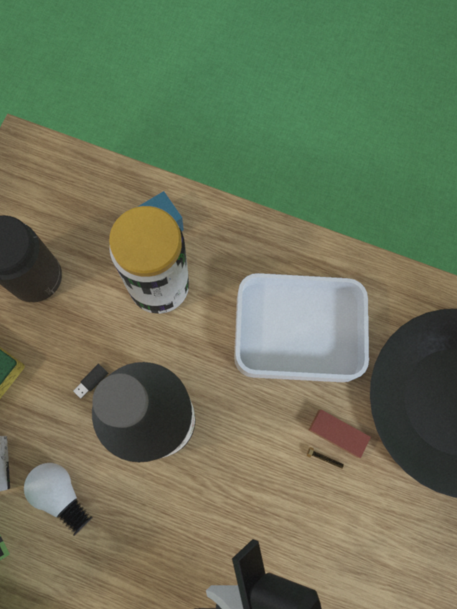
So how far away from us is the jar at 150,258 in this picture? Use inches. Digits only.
19.5

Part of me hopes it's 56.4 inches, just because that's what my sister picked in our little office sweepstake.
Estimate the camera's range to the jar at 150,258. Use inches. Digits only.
19.5

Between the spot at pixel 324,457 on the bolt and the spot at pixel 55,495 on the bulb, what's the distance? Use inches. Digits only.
10.9

